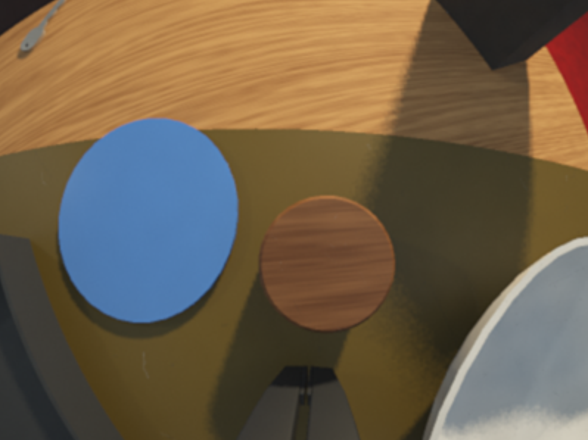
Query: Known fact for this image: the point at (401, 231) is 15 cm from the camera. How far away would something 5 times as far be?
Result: 75 cm
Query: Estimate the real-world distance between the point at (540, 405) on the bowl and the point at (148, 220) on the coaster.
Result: 25 cm
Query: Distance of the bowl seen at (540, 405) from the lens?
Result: 13 cm
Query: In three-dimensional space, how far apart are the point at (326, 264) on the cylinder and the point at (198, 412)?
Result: 10 cm
